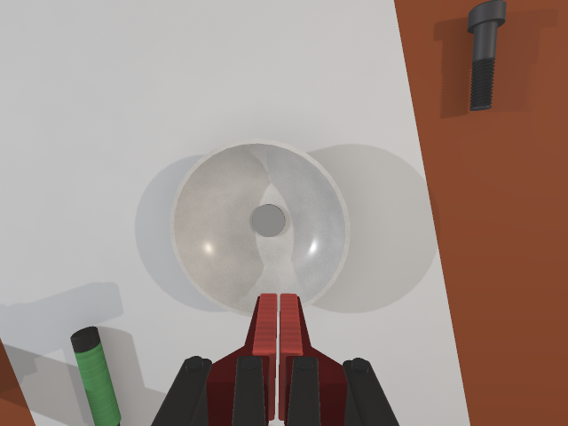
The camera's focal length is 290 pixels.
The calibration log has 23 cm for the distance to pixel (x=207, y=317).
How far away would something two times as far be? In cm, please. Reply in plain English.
That would be 46 cm.
